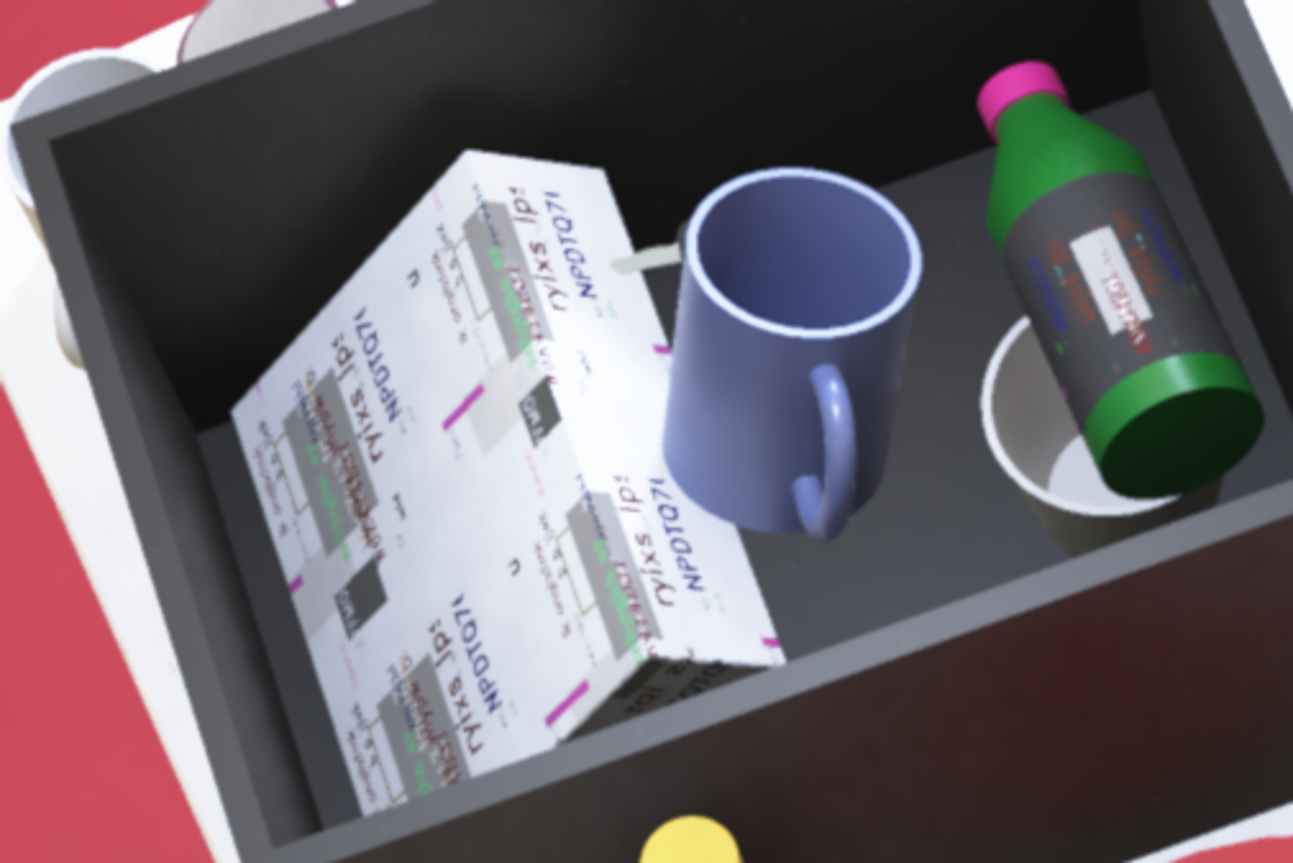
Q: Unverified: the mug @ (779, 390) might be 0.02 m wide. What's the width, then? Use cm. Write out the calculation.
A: Depth ≈ 181.9 cm
Edge pixels: (675, 334), (902, 369)
Span in the image = √((902 - 675)² + (369 - 334)²) = 230 px
Focal length ≈ 5520 px
Real span = depth · span in the image / focal length = 181.9 · 230 / 5520 = 7.6 cm
